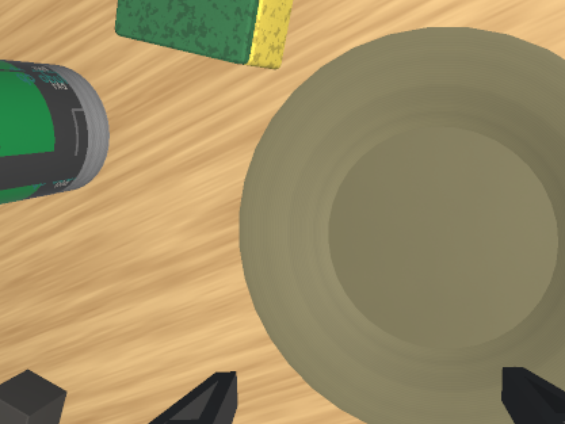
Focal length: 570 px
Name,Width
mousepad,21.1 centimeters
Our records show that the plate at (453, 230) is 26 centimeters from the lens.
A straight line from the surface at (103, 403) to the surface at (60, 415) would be 3.5 centimeters long.
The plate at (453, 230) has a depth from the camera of 26 centimeters.
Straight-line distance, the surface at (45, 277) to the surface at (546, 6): 31.7 centimeters.
